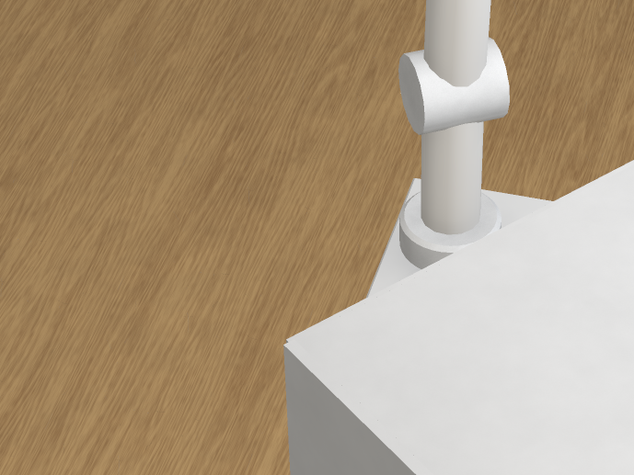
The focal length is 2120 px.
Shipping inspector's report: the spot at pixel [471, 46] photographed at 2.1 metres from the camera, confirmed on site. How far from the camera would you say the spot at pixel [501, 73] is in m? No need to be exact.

2.1 metres

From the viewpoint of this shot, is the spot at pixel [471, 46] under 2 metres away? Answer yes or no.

no

